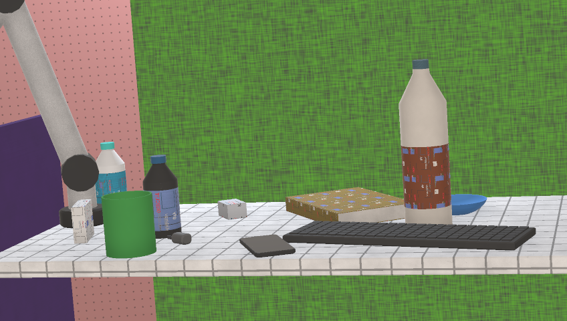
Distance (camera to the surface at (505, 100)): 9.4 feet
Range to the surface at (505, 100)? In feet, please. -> 9.4 feet
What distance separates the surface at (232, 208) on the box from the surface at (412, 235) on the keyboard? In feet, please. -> 1.6 feet
